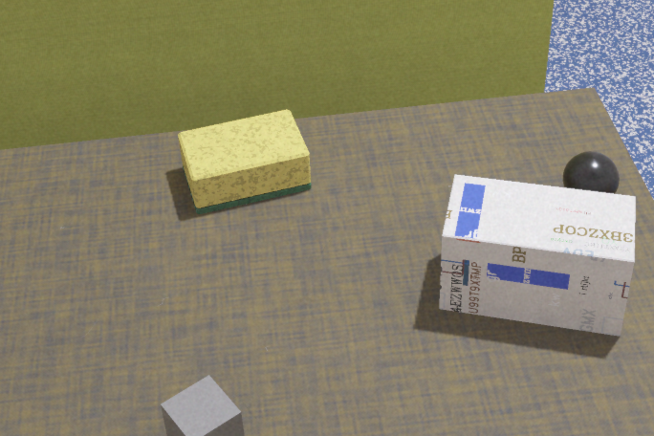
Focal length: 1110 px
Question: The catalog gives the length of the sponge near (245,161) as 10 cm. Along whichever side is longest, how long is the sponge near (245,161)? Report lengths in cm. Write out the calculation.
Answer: Actual size = 10.0 cm (from the question)
So the length is 10.0 cm.
